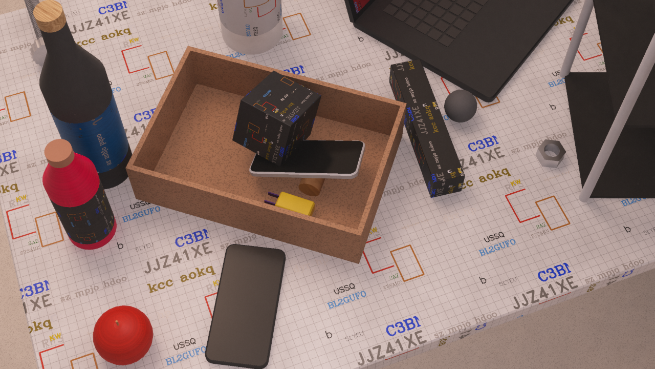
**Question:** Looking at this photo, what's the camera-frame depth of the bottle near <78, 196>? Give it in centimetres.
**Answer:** About 107.3 cm.

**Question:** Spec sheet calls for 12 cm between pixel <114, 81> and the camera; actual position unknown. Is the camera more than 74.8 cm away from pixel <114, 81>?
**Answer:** Yes.

